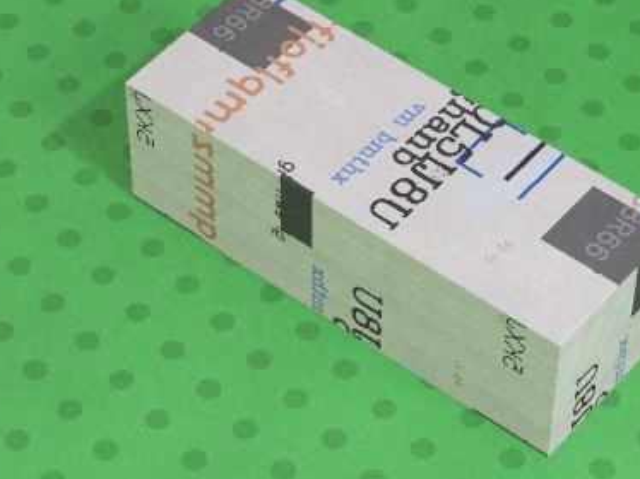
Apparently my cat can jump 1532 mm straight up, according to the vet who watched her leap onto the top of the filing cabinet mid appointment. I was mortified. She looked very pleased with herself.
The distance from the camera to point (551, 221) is 1027 mm.
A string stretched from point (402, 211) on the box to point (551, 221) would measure 56 mm.
